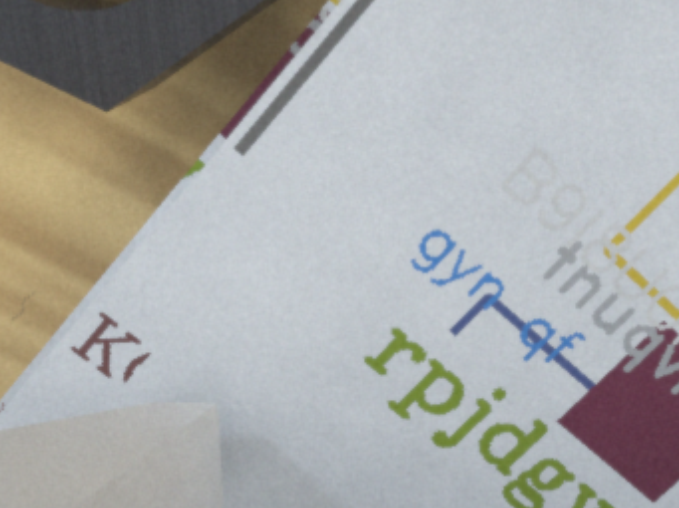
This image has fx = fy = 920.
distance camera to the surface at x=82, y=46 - 9.7 cm.
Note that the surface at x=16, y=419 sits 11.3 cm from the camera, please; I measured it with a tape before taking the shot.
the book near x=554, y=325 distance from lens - 10.6 cm.
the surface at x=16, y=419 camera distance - 11.3 cm.
